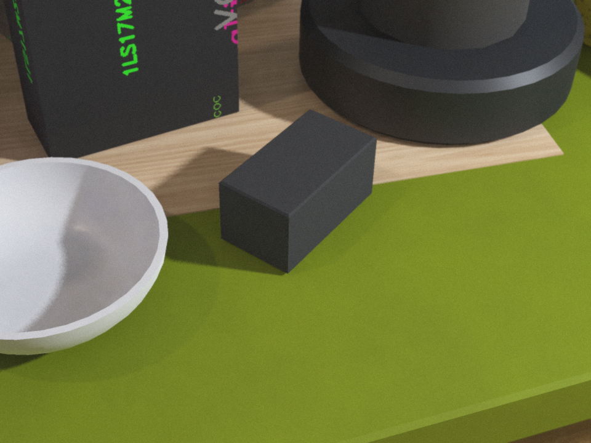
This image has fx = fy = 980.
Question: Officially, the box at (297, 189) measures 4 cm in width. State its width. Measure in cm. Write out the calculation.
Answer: Physical span ~ 4.0 cm (from the question)
No estimate is needed, so the answer is 4.0 cm.
